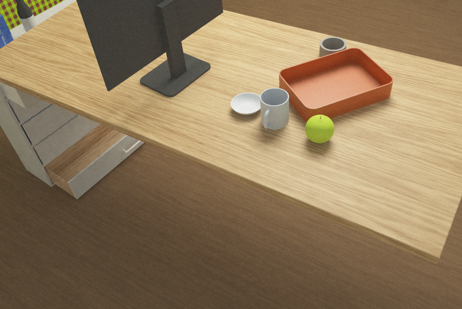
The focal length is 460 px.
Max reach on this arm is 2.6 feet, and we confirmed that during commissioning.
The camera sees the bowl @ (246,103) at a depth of 4.9 feet.
